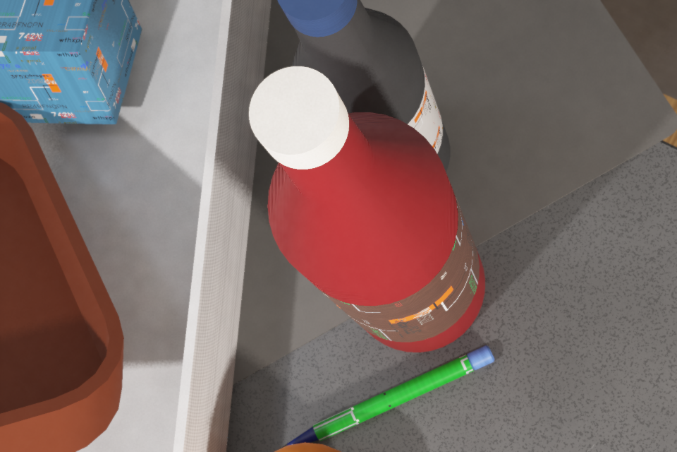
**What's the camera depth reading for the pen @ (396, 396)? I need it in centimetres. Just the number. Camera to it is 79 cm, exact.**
79

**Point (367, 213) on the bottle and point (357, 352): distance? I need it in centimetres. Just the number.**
27.8

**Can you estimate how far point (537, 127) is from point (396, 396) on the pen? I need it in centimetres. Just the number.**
20.2

